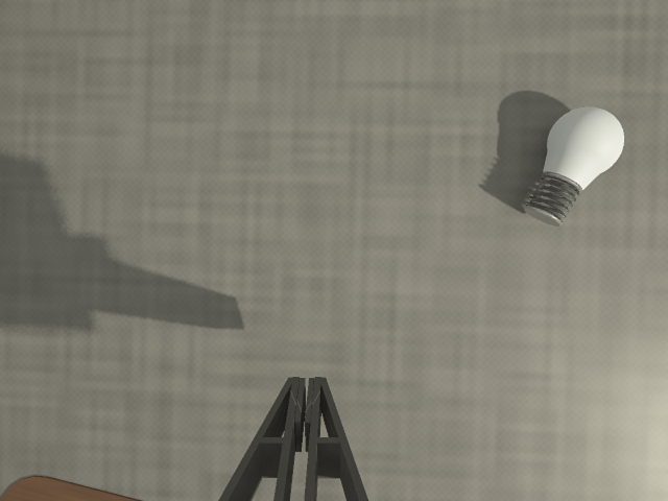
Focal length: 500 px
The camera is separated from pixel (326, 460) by 12.7 centimeters.
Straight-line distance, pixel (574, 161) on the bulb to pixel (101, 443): 20 centimeters.
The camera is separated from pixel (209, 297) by 19.1 centimeters.
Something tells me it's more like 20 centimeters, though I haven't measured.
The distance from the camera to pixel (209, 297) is 19.1 centimeters.
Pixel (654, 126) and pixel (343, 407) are 15.3 centimeters apart.
